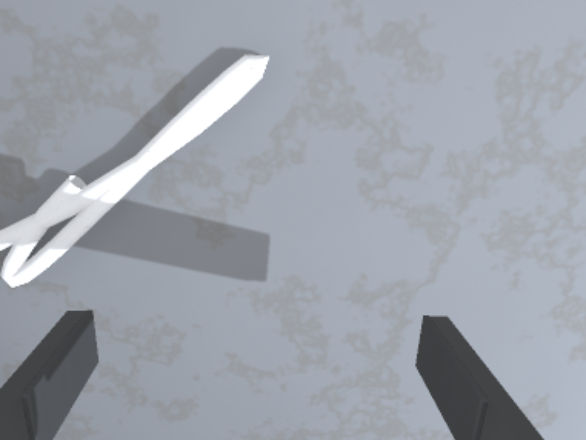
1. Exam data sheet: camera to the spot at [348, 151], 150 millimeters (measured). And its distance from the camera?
150 millimeters
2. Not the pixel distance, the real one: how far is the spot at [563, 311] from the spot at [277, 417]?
approximately 126 millimeters
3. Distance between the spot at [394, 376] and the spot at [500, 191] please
approximately 87 millimeters
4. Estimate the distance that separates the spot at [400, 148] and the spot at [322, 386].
approximately 106 millimeters
